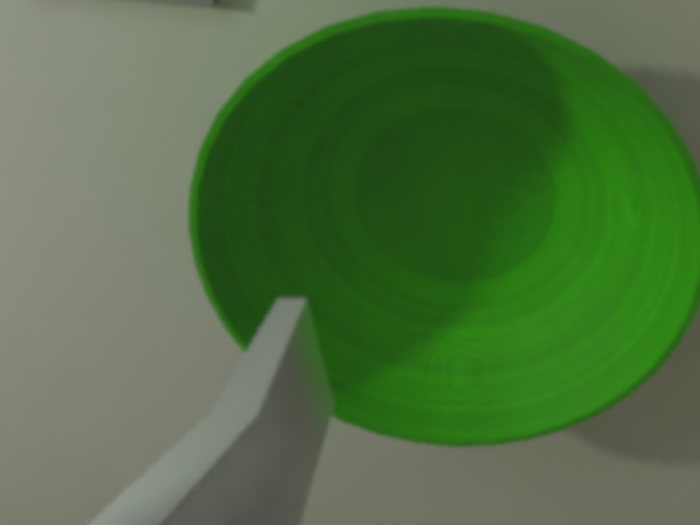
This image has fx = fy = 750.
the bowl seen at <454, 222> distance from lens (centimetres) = 28.7
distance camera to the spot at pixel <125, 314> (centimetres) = 36.1
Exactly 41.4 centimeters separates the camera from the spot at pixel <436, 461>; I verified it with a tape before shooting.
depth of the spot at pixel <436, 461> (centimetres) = 41.4
